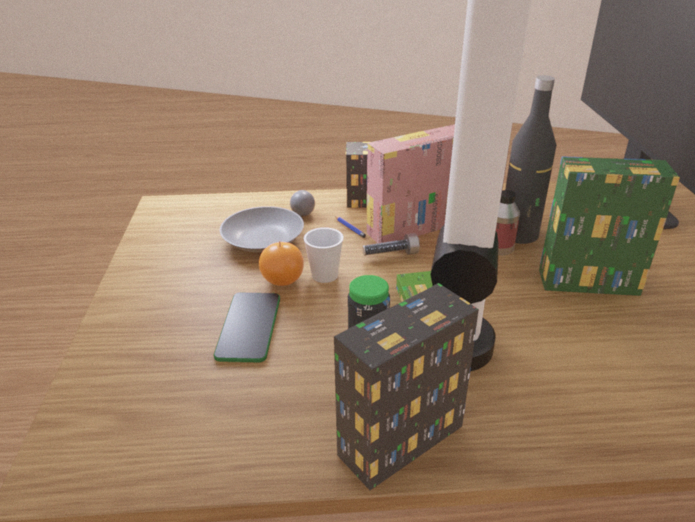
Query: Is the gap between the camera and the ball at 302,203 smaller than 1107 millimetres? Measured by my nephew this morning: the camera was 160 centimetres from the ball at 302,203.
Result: no
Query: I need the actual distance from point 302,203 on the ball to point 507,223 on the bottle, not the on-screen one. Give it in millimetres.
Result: 536 millimetres
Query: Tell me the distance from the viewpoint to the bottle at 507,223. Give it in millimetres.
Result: 1420 millimetres
